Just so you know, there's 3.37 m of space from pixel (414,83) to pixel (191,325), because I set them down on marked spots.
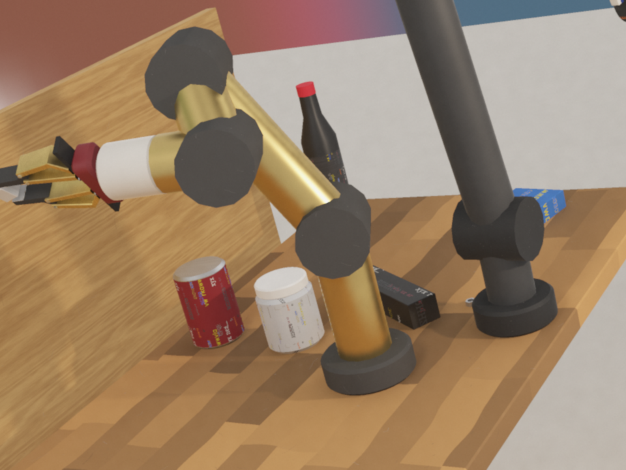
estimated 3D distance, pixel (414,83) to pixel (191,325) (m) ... 3.37
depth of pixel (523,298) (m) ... 1.18
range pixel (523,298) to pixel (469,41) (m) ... 3.94
